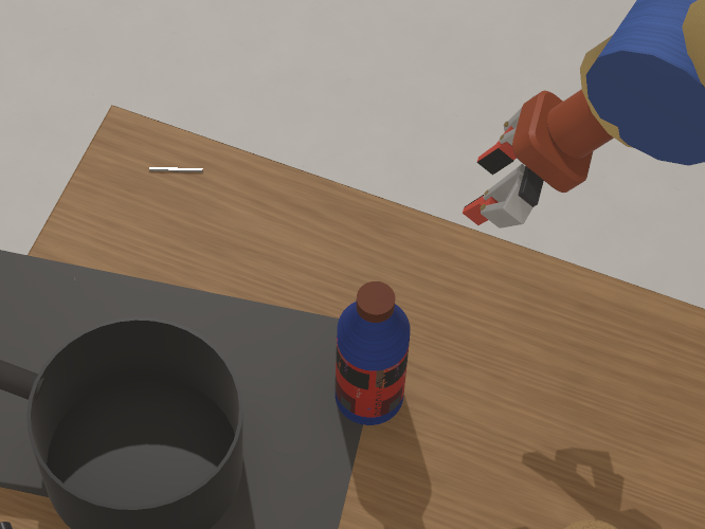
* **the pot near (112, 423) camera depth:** 5.4 feet
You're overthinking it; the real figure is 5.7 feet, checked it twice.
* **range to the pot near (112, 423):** 5.7 feet
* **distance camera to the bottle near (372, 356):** 5.4 feet
